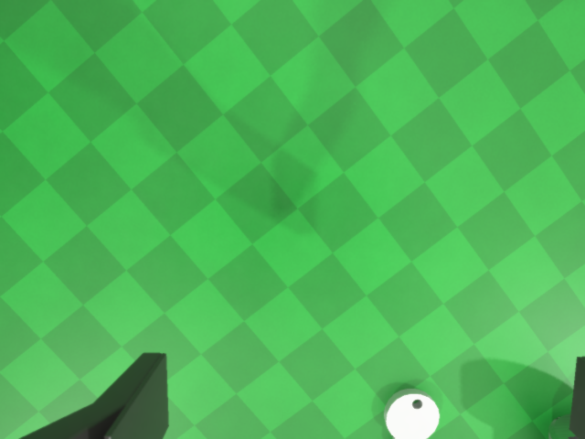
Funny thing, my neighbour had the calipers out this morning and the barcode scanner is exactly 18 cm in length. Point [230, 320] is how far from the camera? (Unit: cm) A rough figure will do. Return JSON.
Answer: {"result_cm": 14}
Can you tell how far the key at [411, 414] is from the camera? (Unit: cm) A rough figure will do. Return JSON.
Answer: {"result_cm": 15}
